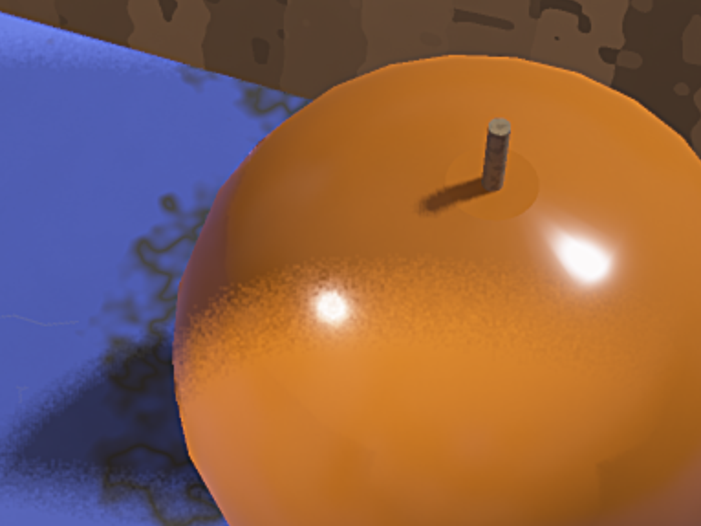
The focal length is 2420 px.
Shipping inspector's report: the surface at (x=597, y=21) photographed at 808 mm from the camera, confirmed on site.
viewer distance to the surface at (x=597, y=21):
808 mm
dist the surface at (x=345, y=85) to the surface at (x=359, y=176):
24 mm
